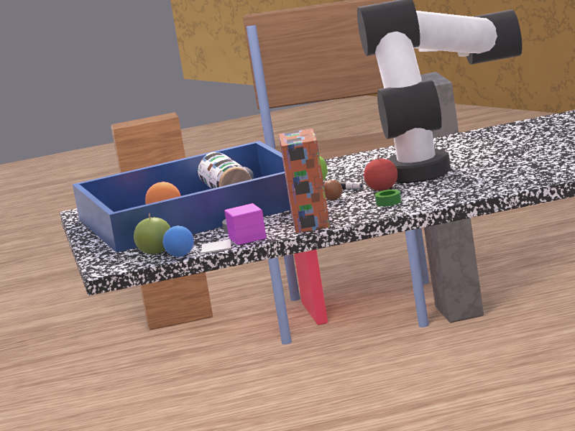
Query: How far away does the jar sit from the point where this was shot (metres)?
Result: approx. 4.2 m
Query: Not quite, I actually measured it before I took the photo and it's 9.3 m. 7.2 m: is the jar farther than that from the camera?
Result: yep
